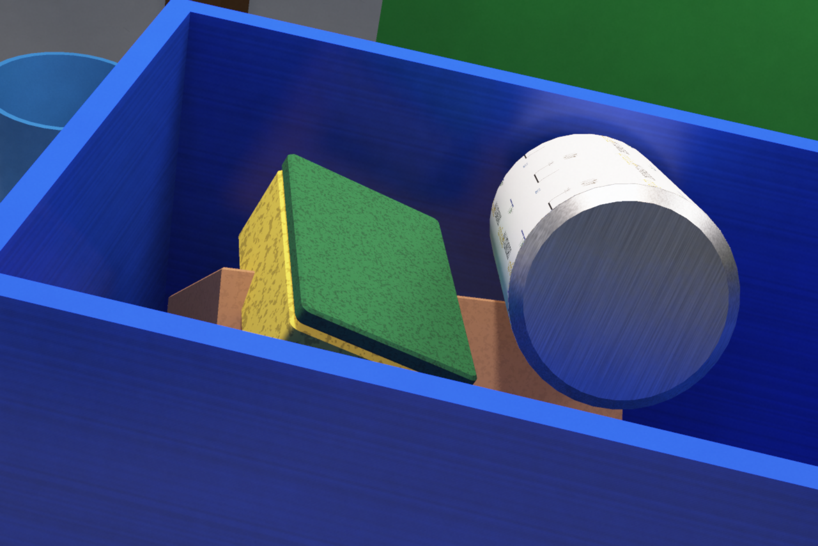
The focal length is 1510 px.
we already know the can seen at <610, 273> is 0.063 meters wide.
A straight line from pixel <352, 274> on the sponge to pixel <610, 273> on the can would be 0.082 meters long.
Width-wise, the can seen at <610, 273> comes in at 0.063 meters.
